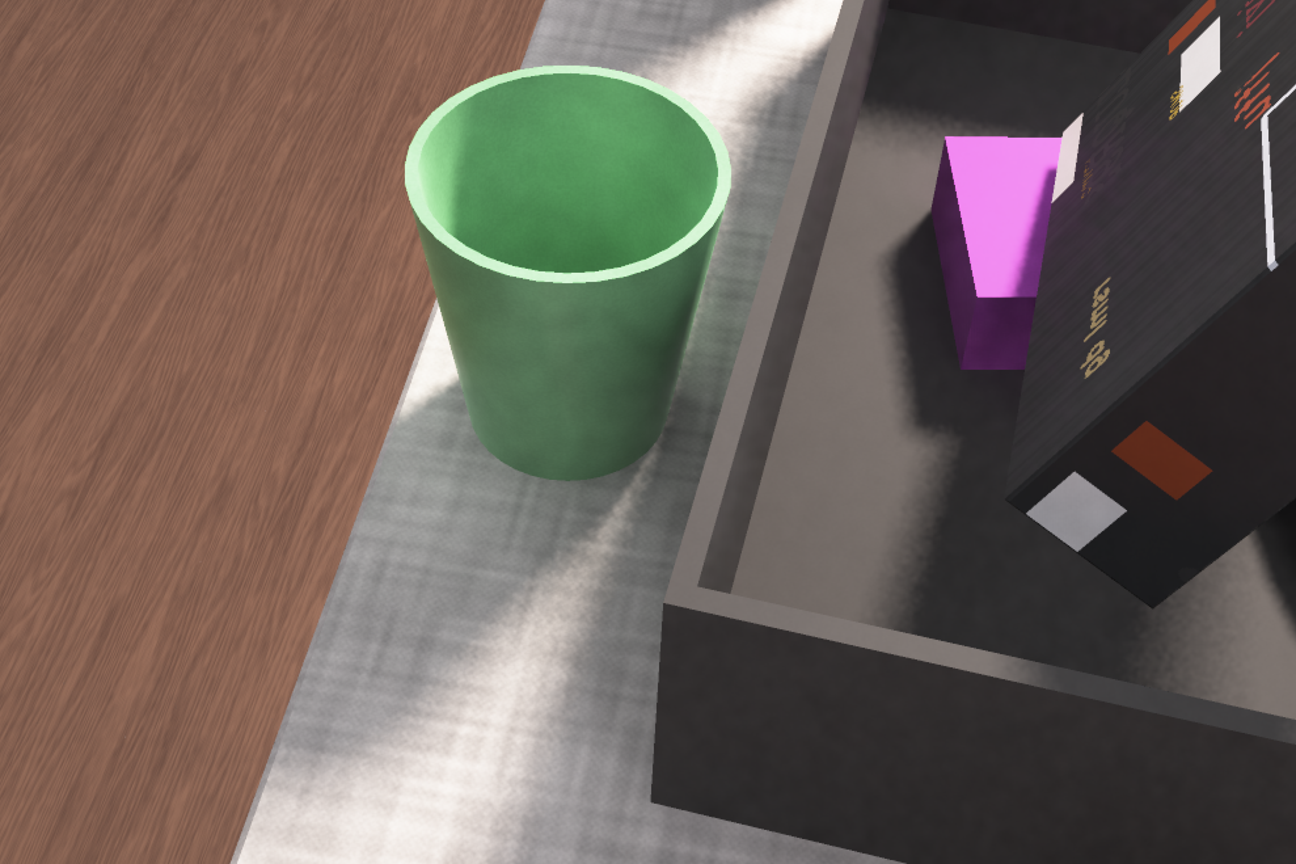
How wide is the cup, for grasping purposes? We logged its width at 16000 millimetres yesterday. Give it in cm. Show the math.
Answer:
16000 millimetres can't be right, so I'll go by the picture.
Distance from the camera ≈ 41.3 cm
Edges: (439, 306), (718, 229)
Size in the image = sqrt((718 - 439)^2 + (306 - 229)^2) = 289 px
Focal length ≈ 1830 px
Actual size = distance from the camera * size in the image / focal length = 41.3 * 289 / 1830 = 6.5 cm
